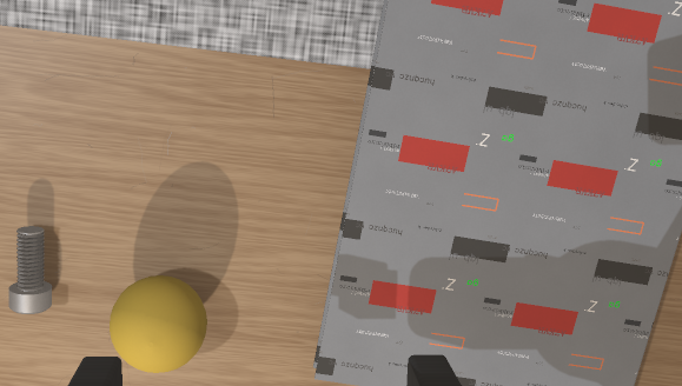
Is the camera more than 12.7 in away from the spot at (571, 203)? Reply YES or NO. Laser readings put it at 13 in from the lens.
YES
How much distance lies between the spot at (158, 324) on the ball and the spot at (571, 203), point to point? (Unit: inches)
~7.7 in
